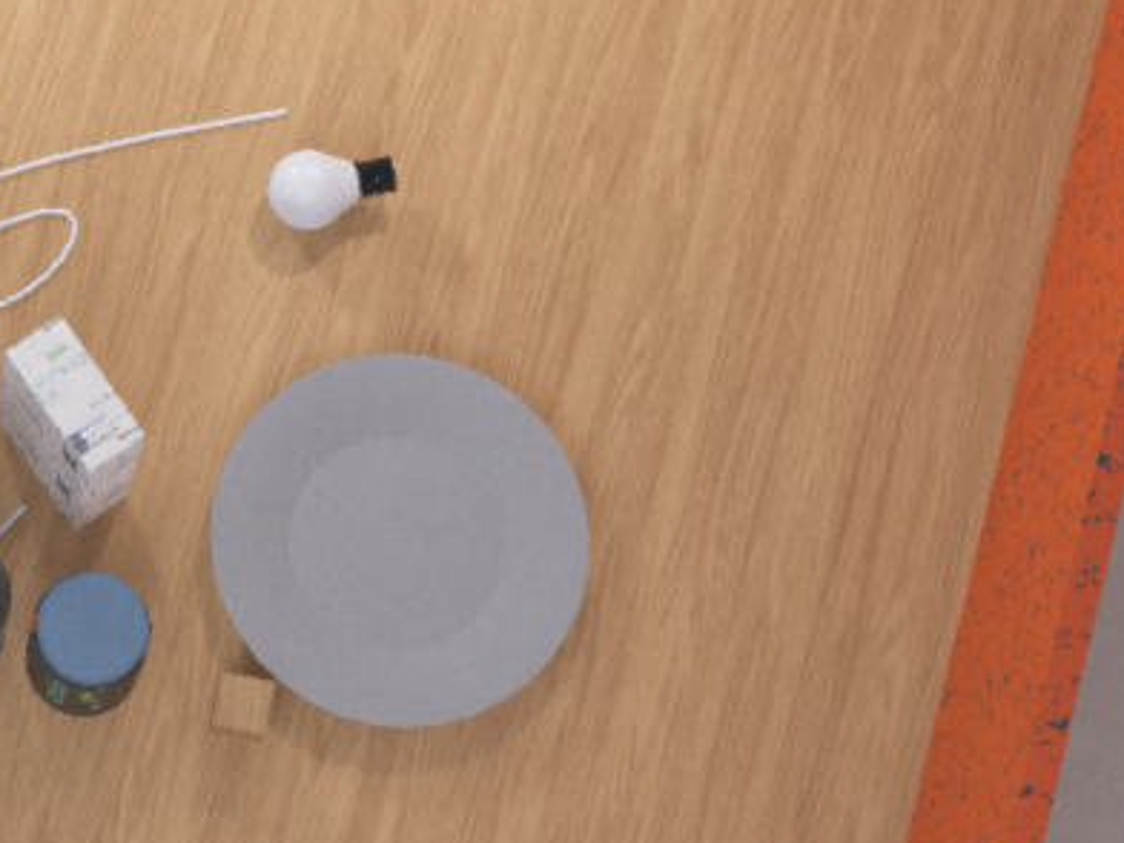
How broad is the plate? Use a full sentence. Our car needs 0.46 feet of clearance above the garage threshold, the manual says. Edge to edge, the plate spans 0.8 feet.
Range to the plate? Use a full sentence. Relative to the camera, the plate sits at a depth of 8.3 feet.
